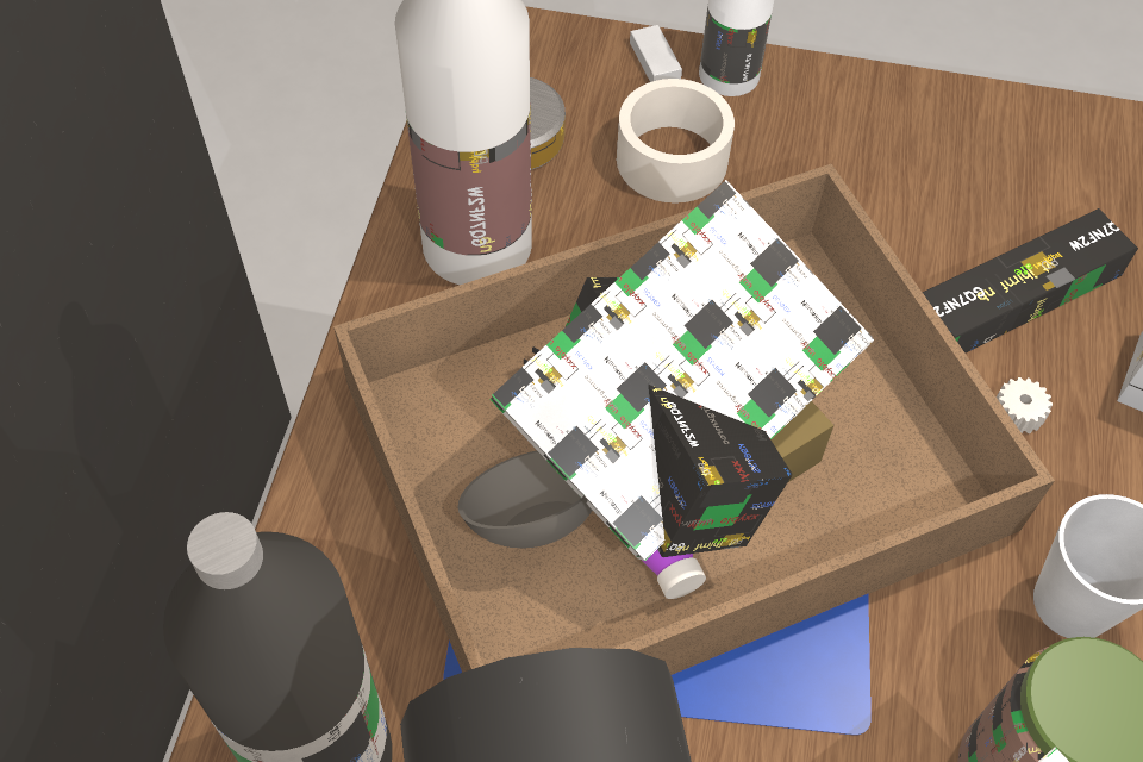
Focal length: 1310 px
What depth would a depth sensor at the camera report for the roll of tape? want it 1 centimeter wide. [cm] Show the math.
True span ~ 9.1 cm
Edge pixels: (617, 136), (730, 144)
Span in the image = sqrt((730 - 617)**2 + (144 - 136)**2) = 113 px
Depth = focal length * true span / span in the image = 1310 * 9.1 / 113 = 105.5 cm
